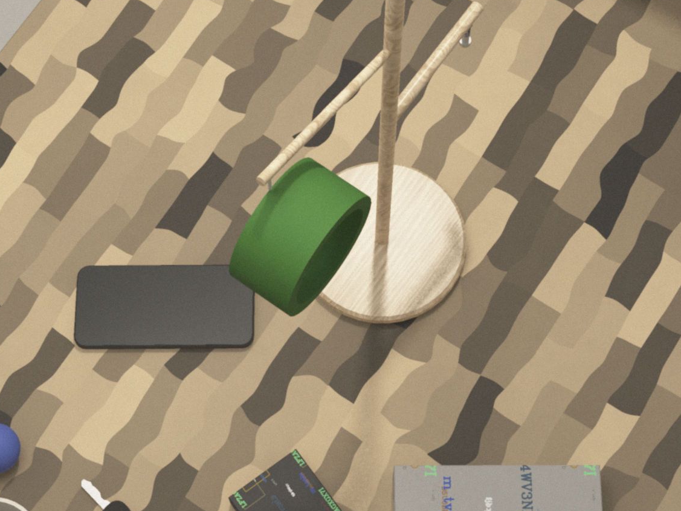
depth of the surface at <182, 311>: 54.7 in
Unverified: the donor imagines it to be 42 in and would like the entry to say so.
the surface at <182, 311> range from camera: 54.7 in
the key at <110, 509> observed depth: 52.5 in
